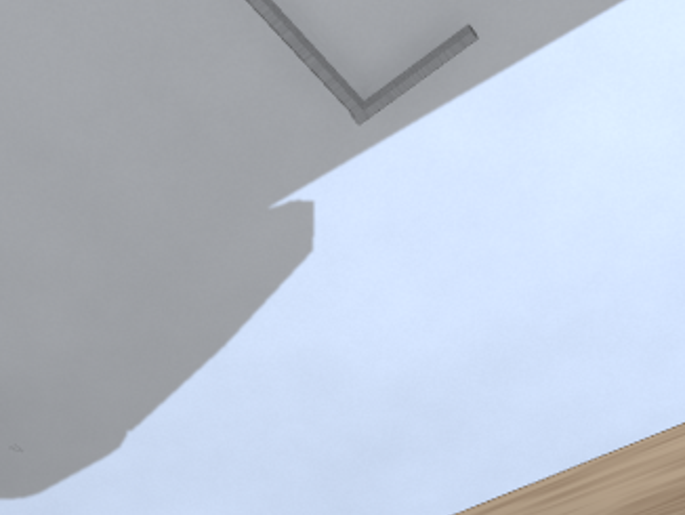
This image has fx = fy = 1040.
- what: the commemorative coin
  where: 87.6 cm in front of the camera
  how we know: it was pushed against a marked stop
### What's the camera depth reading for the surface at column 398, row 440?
~26.6 cm.

